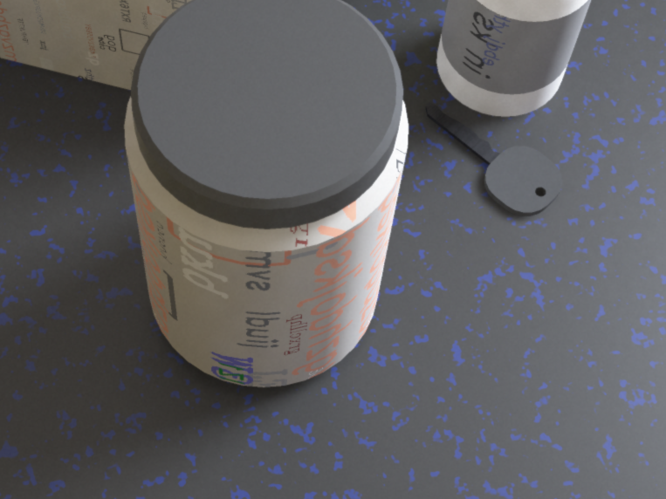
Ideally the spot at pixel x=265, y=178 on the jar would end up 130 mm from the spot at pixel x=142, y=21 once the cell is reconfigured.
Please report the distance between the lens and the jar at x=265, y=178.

347 mm

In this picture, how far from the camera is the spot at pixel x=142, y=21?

464 mm

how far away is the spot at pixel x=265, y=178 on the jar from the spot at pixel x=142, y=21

140 mm

